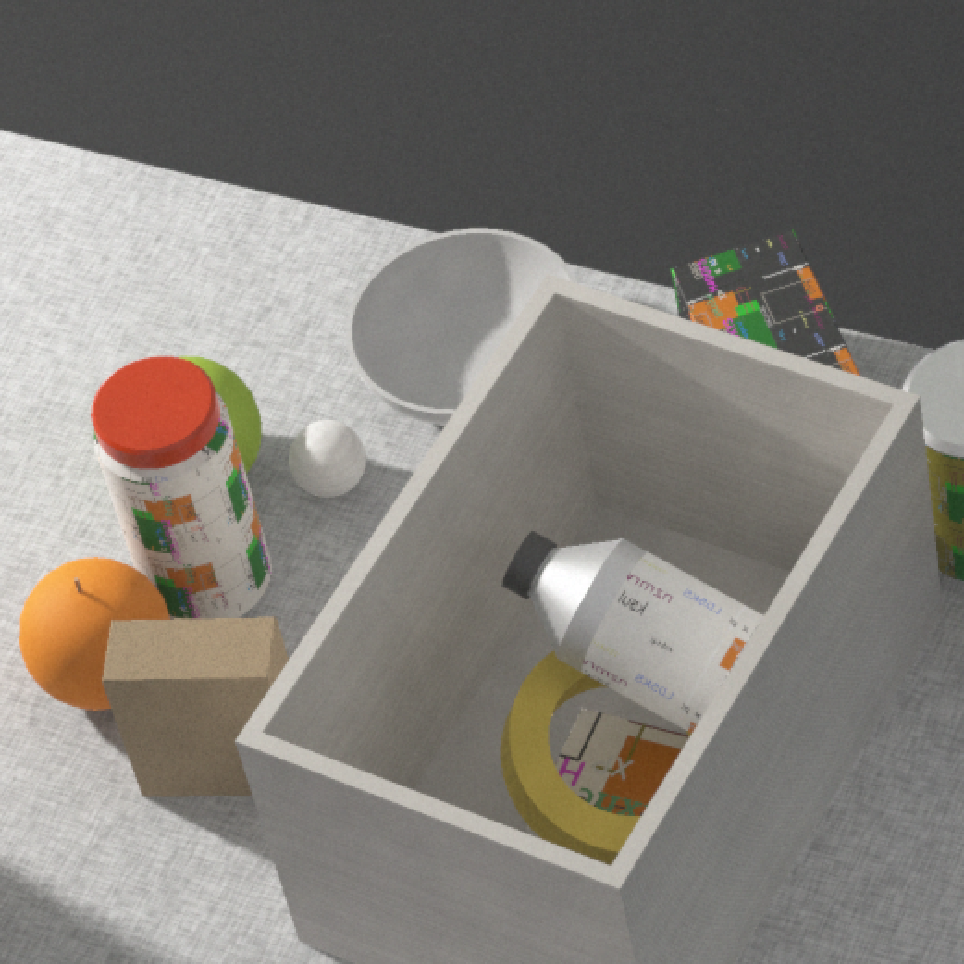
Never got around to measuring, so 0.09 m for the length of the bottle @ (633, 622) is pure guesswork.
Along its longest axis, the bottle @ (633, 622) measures 0.12 m.
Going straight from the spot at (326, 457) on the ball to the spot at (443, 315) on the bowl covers 0.13 m.
